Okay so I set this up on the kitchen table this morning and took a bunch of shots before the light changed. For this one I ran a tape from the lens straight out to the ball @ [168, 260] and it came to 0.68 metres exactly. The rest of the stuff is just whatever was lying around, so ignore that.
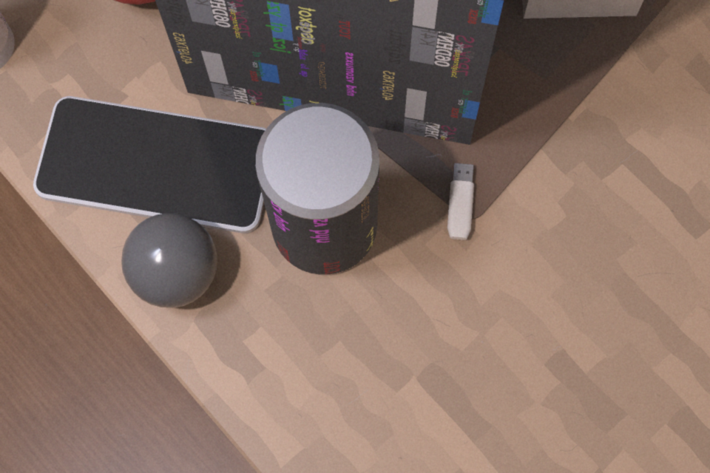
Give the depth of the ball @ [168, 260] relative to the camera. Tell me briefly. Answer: 0.68 metres from the camera.
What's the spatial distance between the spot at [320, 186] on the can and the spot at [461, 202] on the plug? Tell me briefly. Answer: I get 0.142 metres.
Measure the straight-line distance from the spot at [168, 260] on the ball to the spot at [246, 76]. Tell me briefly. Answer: Straight line: 0.126 metres.
